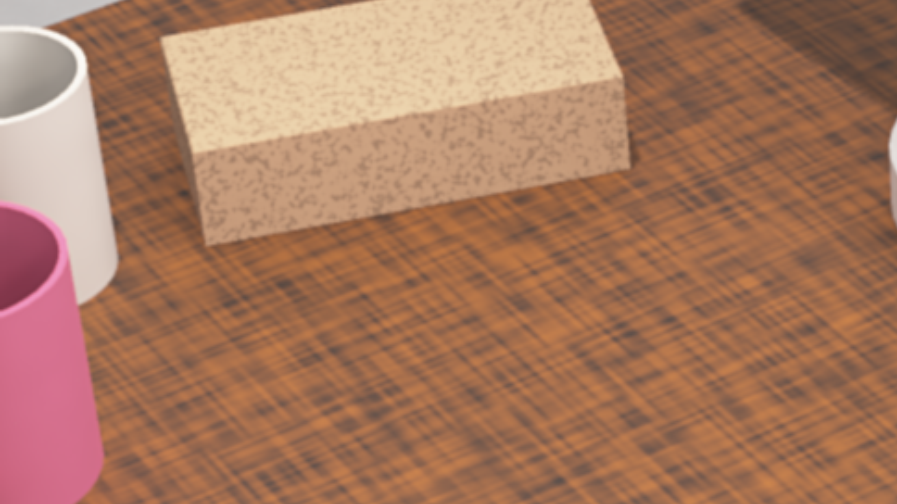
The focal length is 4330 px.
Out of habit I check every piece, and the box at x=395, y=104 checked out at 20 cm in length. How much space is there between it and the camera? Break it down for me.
True size ≈ 20.0 cm, as given
Opposite edges: (178, 142), (618, 65)
Size in pixels = √((618 - 178)² + (142 - 65)²) = 447 px
Distance = focal length × true size / size in pixels = 4330 × 20.0 / 447 = 193.7 cm
